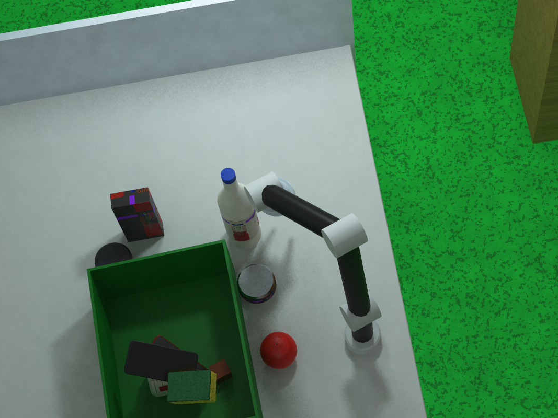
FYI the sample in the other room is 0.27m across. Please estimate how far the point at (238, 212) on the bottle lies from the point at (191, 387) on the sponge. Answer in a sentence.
It comes to 0.39m.
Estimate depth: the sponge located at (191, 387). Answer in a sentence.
The camera is 2.49m from the sponge located at (191, 387).
